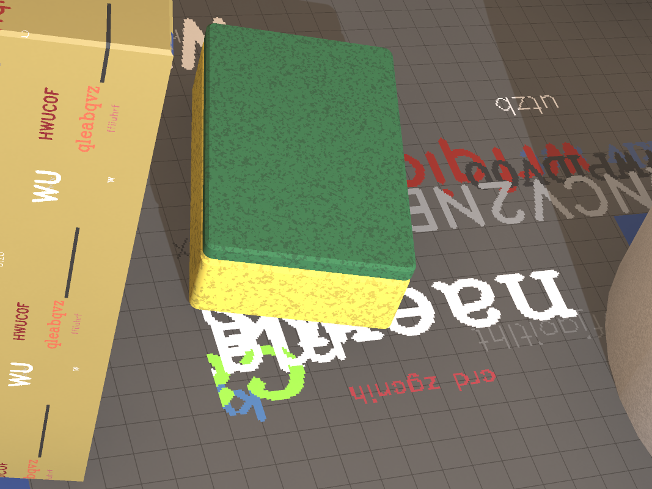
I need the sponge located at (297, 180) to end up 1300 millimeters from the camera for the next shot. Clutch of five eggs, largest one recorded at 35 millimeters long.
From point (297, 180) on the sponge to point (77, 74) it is 169 millimeters.
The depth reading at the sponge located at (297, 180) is 452 millimeters.
